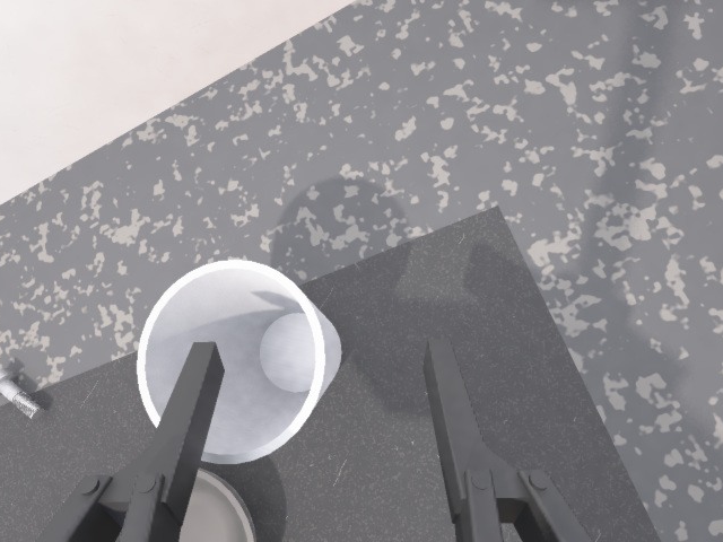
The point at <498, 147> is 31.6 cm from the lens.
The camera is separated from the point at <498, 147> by 31.6 cm.
